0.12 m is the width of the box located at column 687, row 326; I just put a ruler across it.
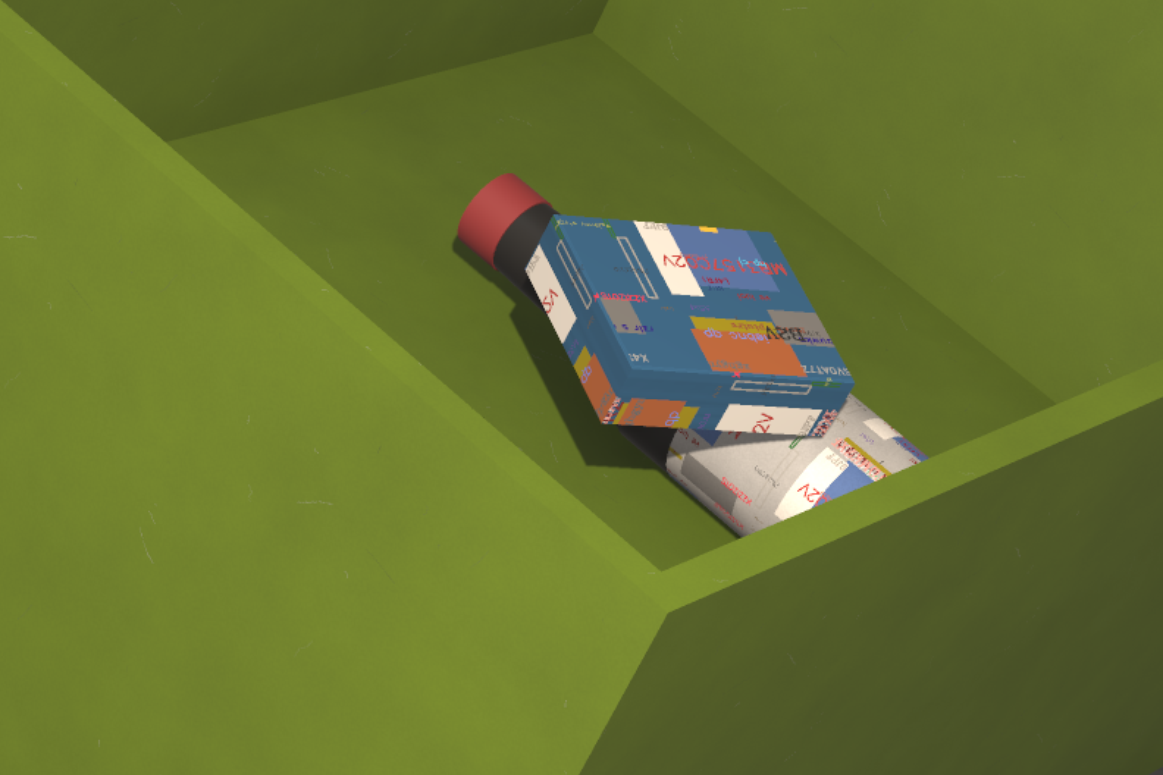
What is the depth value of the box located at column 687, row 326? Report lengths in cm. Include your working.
True size = 12.0 cm (given)
Endpoints: (548, 316), (827, 335)
Size in the image = √((827 − 548)² + (335 − 316)²) = 280 px
Focal length ≈ 4210 px
Distance = focal length × true size / size in the image = 4210 × 12.0 / 280 = 180.4 cm
